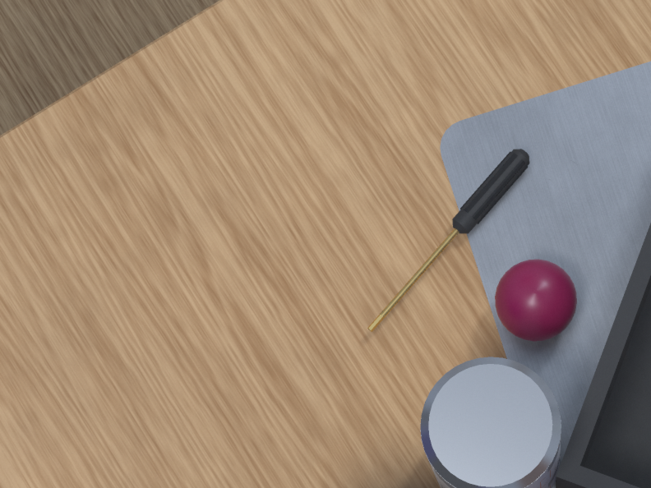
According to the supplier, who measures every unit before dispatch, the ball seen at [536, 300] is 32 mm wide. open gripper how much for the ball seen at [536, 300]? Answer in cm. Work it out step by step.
Actual size: about 3.2 cm (your figure)
There's nothing to calculate: the width is 3.2 cm.
